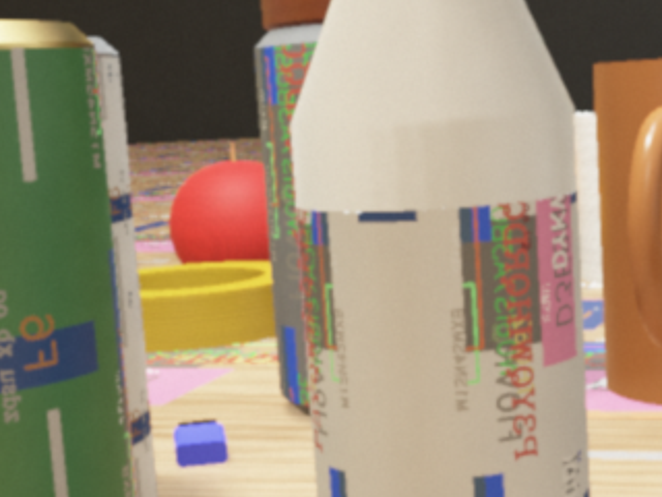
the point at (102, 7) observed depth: 355.3cm.
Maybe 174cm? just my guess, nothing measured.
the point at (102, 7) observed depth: 355.3cm.
